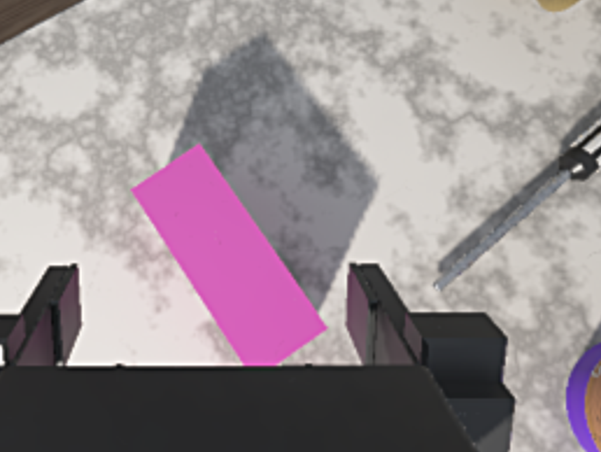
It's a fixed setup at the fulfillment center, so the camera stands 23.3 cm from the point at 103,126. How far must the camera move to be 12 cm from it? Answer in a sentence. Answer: That comes to 11.3 cm.
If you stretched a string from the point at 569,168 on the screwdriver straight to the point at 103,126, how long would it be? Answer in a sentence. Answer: I get 17.6 cm.
